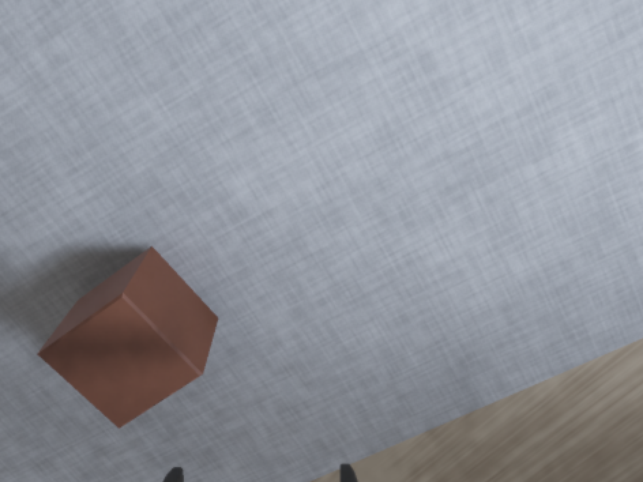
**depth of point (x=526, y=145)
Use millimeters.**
~161 millimeters

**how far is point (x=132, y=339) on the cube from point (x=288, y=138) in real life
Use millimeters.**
~67 millimeters

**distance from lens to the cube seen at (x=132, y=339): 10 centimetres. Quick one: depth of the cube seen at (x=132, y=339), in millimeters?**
100 millimeters

